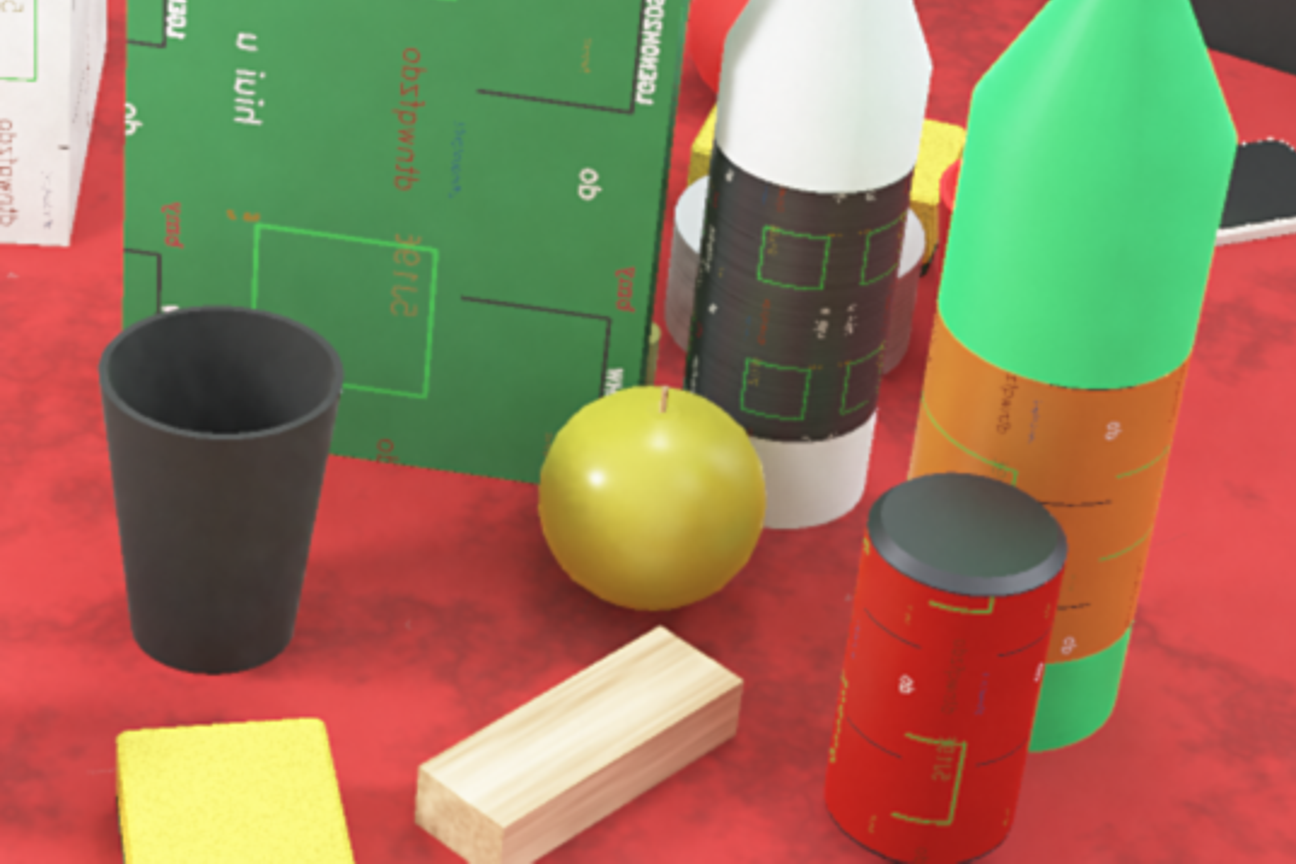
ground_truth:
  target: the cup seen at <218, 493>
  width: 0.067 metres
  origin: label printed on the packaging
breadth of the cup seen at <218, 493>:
0.067 metres.
